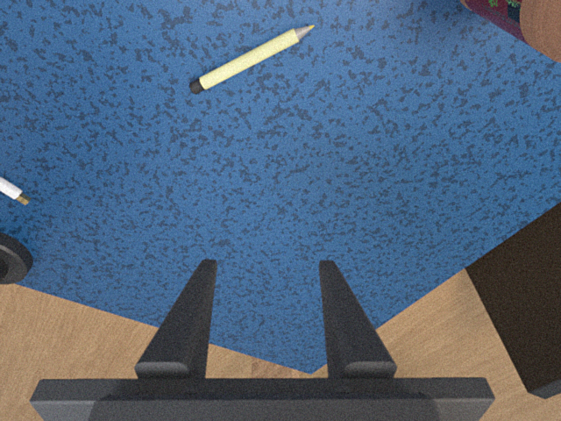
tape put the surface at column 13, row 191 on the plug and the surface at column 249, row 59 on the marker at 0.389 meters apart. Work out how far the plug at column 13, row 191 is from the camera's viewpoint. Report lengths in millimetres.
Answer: 528 mm
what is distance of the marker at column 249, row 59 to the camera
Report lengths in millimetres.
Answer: 411 mm
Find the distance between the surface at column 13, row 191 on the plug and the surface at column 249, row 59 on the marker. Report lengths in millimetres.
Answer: 389 mm
